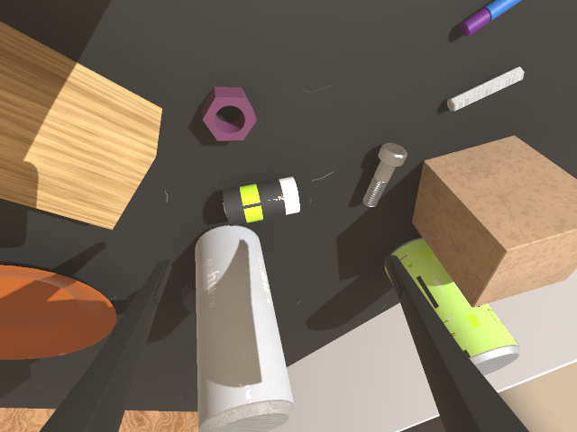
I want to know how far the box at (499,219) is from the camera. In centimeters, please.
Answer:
19.5cm
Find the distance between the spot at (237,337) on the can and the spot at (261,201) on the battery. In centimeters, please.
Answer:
8.5cm
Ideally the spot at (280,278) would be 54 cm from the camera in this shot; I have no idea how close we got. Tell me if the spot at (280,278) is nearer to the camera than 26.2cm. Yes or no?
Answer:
No
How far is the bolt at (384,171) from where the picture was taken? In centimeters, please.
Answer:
22.4cm
